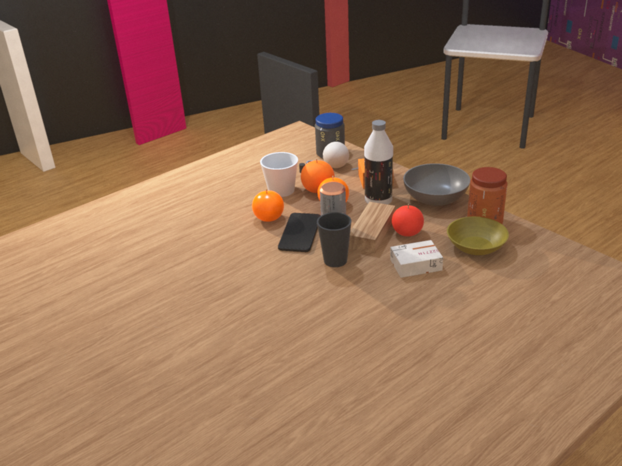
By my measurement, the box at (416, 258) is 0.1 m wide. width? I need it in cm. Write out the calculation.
Actual span = 10.0 cm (from the question)
There's nothing to calculate: the width is 10.0 cm.
